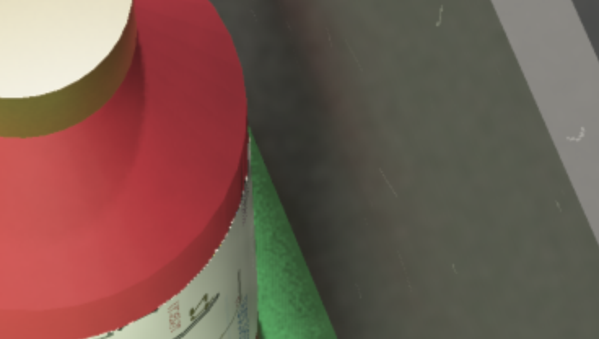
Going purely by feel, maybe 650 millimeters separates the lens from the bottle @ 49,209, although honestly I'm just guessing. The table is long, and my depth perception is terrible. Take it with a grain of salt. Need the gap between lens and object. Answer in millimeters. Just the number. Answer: 644
